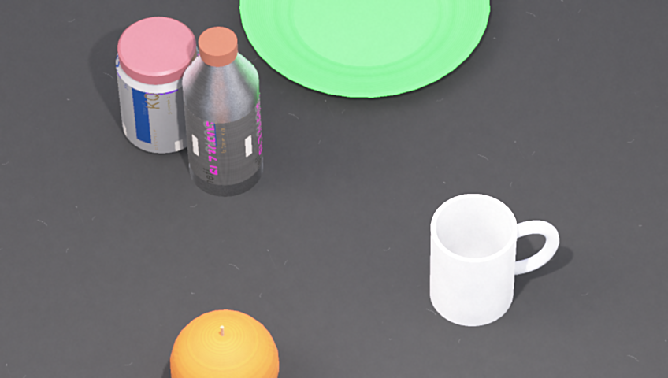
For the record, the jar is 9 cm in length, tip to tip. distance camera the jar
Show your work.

Actual size = 9.0 cm (as stated)
Edge pixels: (145, 149), (162, 17)
Size in the image = sqrt((162 - 145)^2 + (149 - 17)^2) = 133 px
Focal length ≈ 2970 px
Depth = focal length * actual size / size in the image = 2970 * 9.0 / 133 = 201.0 cm
